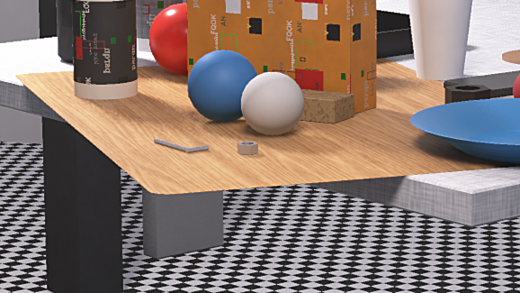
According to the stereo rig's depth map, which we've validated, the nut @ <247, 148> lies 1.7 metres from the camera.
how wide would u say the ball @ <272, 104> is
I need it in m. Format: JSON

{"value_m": 0.06}

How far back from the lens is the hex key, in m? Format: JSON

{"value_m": 1.72}

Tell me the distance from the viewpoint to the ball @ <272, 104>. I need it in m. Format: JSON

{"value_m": 1.75}

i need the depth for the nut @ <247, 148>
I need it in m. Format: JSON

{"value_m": 1.7}

